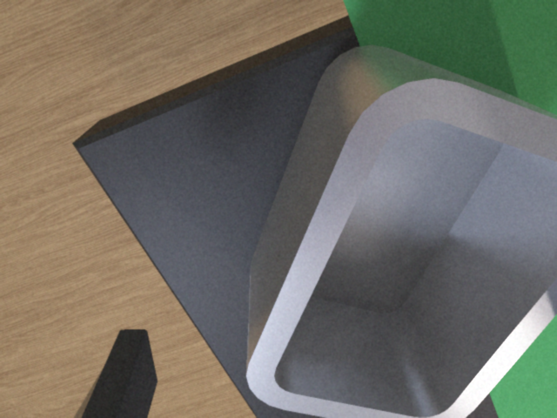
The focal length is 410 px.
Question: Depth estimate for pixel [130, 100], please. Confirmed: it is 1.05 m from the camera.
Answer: It's 1.05 m, as stated.

